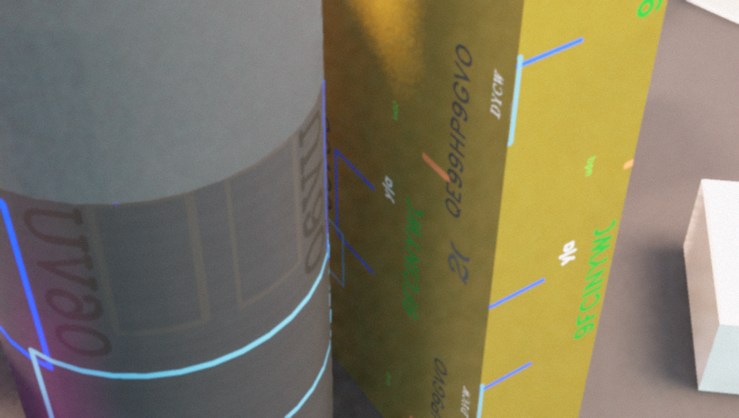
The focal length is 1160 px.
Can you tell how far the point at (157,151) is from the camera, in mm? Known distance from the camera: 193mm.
193mm
